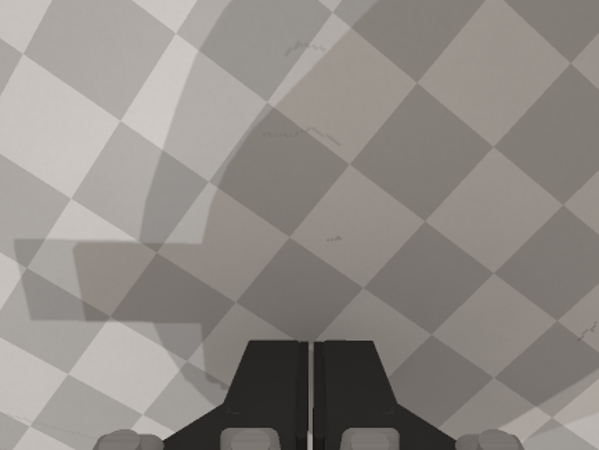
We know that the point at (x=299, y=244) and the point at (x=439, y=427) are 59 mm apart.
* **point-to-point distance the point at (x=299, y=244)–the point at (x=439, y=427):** 59 mm
